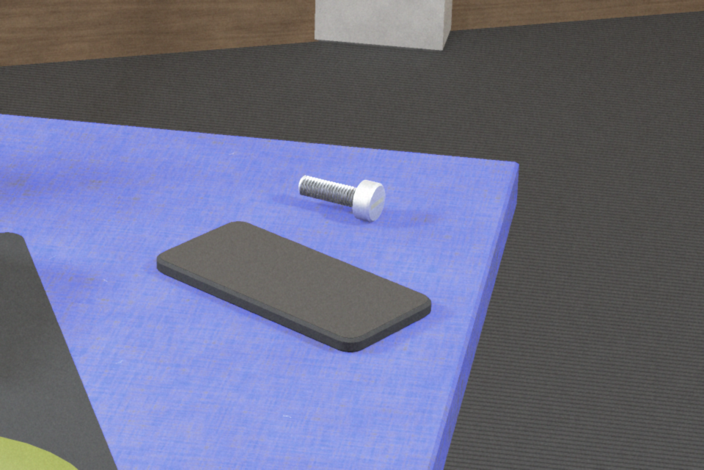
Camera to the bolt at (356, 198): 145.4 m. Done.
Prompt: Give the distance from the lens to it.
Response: Roughly 145.4 cm. The 145.4 m figure must have the wrong number or unit.

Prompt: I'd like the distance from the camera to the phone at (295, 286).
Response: 137 cm

